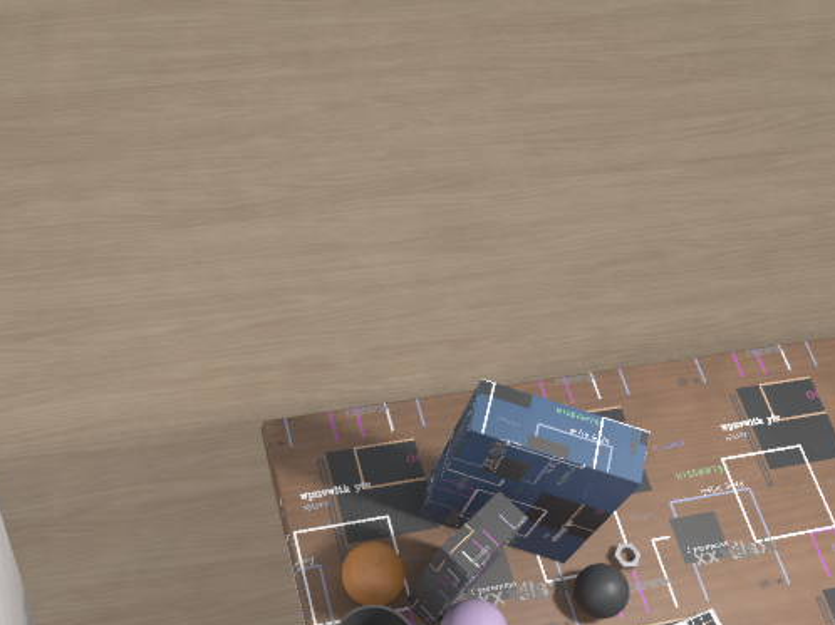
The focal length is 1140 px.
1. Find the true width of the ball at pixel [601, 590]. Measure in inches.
2.2 inches
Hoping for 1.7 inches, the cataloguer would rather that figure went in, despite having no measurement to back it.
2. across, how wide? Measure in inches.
2.2 inches
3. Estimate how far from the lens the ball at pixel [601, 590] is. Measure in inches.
45.3 inches
